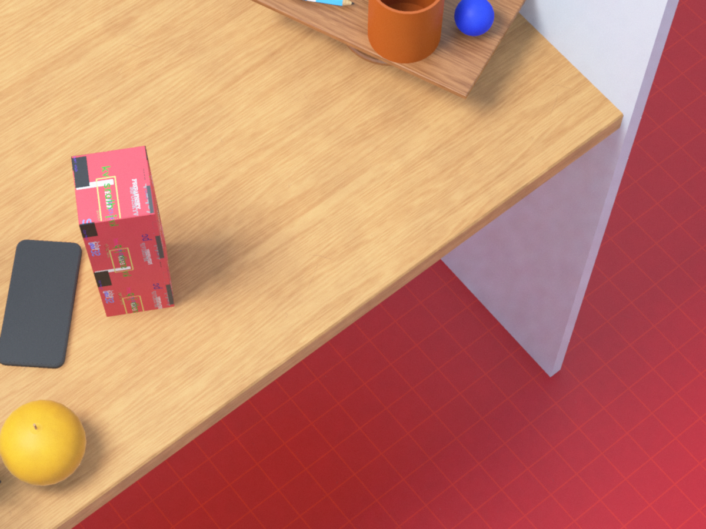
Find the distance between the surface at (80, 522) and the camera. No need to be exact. The depth is 2.3 m.
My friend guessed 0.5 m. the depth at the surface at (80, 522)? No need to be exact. Close to 2.3 m.
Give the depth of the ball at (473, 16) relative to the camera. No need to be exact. Roughly 1.7 m.
